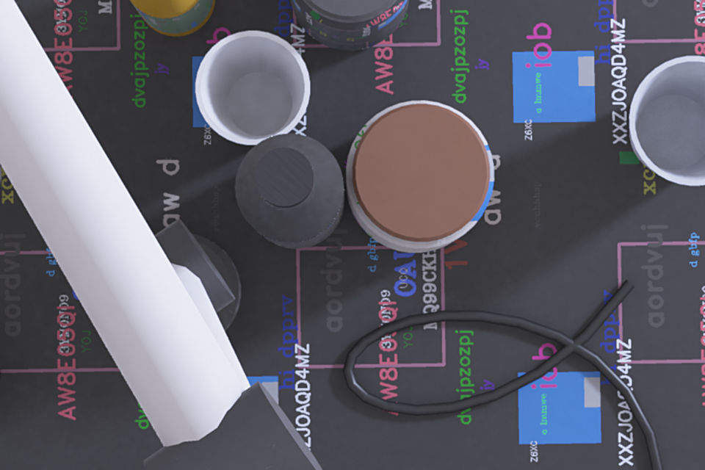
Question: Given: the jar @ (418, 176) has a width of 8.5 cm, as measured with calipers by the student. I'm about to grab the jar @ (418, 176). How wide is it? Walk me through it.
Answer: Real size ~ 8.5 cm (from the question)
There's nothing to calculate: the width is 8.5 cm.
